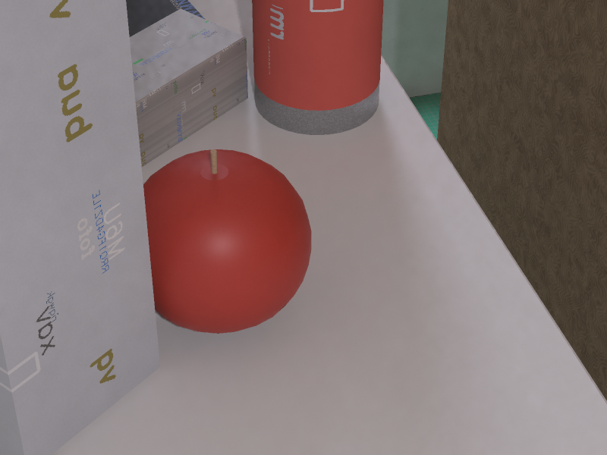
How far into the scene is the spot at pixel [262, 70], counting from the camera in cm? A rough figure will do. Around 66cm
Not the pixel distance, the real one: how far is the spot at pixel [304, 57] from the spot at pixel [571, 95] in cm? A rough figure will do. Around 49cm
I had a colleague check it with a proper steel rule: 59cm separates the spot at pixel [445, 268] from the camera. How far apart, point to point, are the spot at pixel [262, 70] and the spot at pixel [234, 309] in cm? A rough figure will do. Around 18cm
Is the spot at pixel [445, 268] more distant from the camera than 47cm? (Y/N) Y
